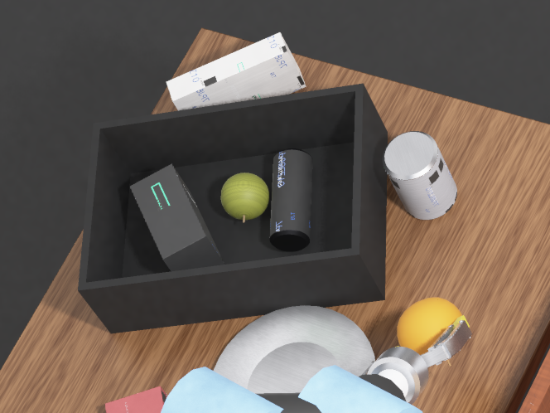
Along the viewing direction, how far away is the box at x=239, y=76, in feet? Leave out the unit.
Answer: 10.8
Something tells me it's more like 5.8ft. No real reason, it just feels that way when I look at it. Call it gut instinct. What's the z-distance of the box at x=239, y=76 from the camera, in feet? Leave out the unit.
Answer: 10.8
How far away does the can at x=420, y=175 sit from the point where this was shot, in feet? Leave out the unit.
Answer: 10.1
